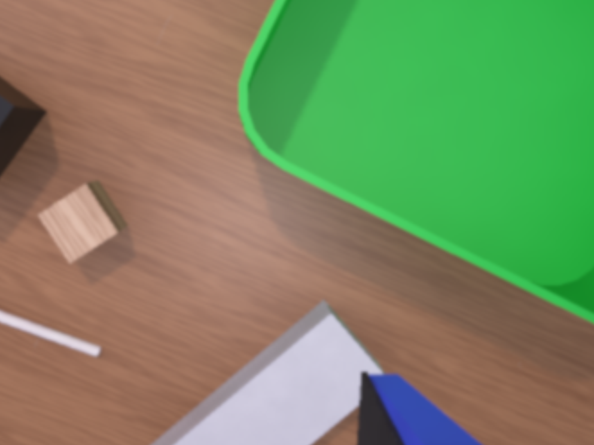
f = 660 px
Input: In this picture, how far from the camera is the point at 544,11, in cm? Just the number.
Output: 34
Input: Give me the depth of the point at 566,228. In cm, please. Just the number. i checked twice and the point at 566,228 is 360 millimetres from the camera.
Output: 36
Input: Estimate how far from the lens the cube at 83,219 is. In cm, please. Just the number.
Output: 31.3
